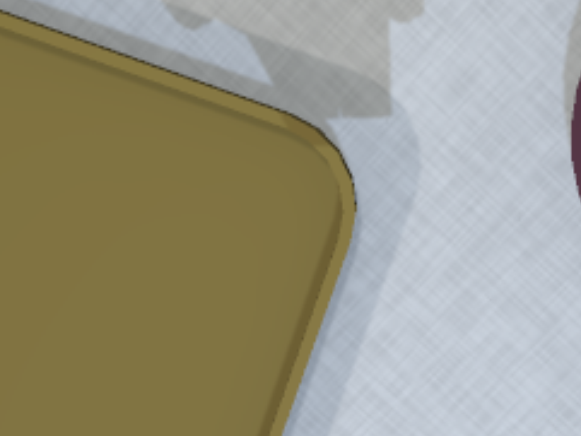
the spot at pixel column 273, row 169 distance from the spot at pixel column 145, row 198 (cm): 3.5
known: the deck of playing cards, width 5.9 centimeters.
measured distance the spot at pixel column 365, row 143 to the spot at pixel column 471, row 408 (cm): 8.1
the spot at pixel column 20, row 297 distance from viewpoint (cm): 24.3
